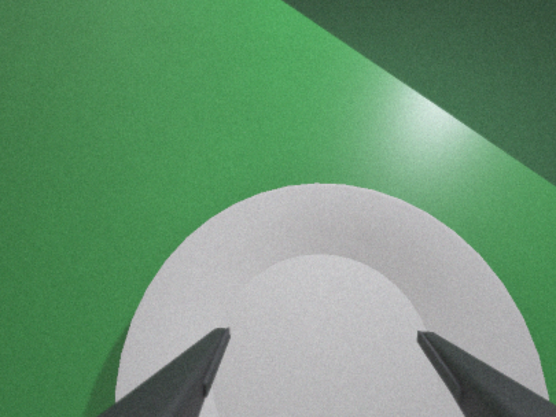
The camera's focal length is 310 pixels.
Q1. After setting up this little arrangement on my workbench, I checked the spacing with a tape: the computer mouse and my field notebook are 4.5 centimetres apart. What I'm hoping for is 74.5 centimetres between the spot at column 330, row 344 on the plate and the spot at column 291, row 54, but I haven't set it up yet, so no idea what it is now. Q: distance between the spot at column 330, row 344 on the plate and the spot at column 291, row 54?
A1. Approximately 29.6 centimetres.

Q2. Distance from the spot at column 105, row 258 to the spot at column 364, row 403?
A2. Approximately 21 centimetres.

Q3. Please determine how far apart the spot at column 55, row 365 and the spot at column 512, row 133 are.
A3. Approximately 130.5 centimetres.

